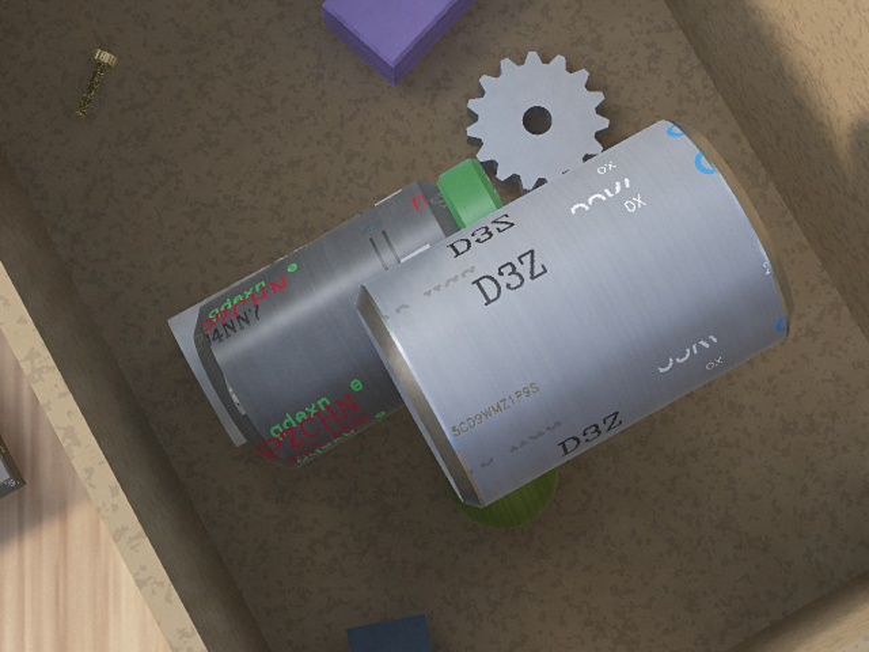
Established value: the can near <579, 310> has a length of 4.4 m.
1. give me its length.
It looks closer to 4.4in, so I'd double-check that 4.4 m.
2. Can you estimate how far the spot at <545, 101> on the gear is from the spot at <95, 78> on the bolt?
6.6in
